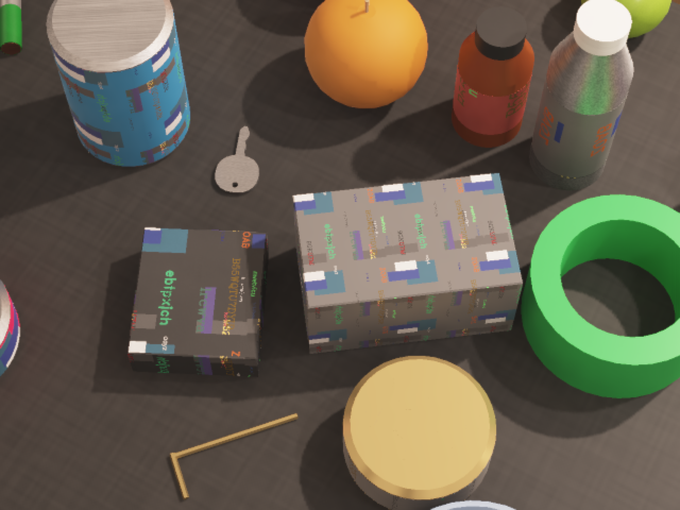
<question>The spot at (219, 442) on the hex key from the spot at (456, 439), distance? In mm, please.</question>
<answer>137 mm</answer>
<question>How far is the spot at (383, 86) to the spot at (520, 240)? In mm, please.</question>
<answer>128 mm</answer>
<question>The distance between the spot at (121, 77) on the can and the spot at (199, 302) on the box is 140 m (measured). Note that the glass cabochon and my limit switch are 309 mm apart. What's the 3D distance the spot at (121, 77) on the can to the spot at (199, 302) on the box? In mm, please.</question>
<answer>That 140 m doesn't fit this picture. I'd estimate 138 mm.</answer>
